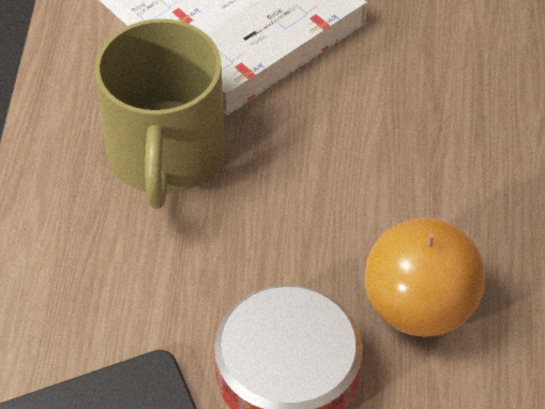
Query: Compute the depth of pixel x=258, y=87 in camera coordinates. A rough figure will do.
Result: 98 cm.
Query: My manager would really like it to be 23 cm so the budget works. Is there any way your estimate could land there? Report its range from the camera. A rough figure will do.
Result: 98 cm.
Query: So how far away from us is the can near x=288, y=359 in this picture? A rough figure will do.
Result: 82 cm.
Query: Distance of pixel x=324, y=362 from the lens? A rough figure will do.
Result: 82 cm.
